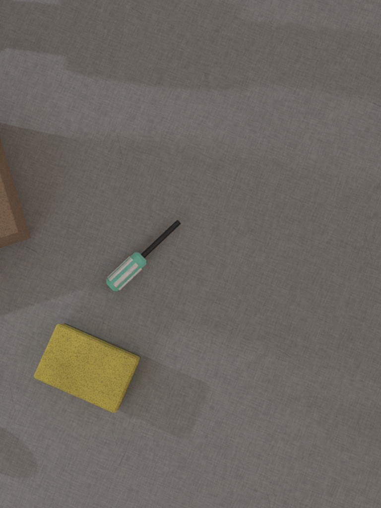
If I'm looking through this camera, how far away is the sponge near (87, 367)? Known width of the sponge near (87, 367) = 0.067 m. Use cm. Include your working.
Actual span ≈ 6.7 cm (from the question)
Edges: (74, 395), (100, 338)
Span in the image = √((100 - 74)² + (395 - 338)²) = 63 px
Focal length ≈ 590 px
Depth = focal length · actual span / span in the image = 590 · 6.7 / 63 = 62.7 cm
